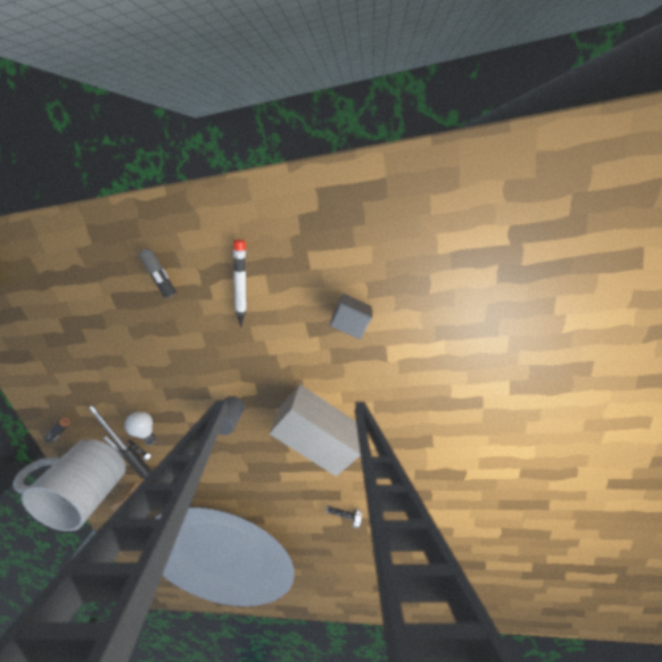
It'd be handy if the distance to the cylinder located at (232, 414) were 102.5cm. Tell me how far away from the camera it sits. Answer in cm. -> 38.6 cm
